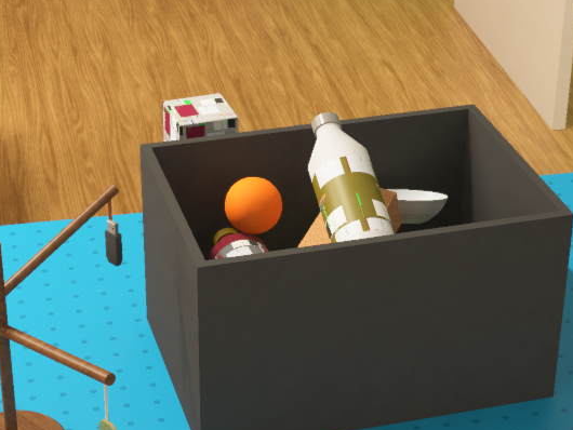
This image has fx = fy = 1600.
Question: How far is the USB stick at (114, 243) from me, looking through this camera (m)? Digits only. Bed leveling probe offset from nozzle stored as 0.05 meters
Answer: 1.57

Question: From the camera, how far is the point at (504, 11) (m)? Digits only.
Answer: 4.17

